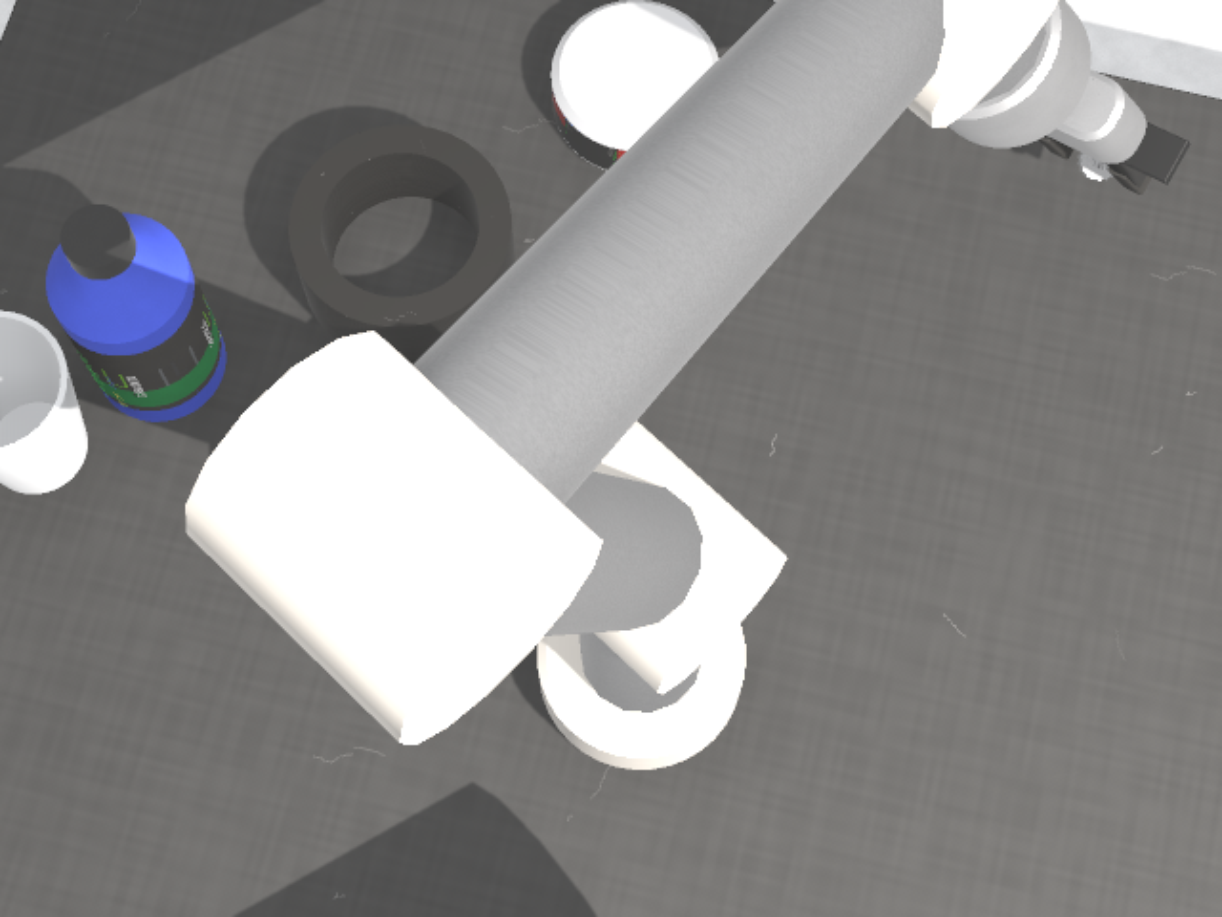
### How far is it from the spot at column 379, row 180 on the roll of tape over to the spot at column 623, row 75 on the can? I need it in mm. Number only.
132

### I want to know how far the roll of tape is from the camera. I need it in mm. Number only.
1052

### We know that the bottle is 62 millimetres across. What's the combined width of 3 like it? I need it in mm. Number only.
186

